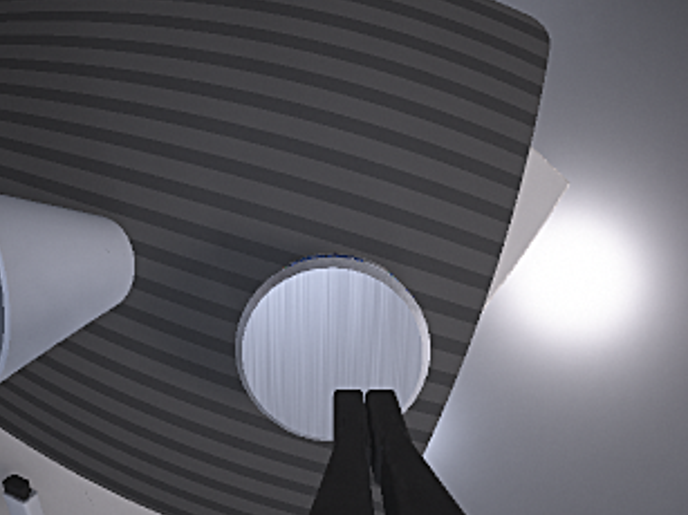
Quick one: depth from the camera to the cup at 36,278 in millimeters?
About 108 mm from the camera.
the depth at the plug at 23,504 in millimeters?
Around 193 mm.
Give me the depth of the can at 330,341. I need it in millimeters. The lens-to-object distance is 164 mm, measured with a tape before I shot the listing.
The camera is 164 mm from the can at 330,341.
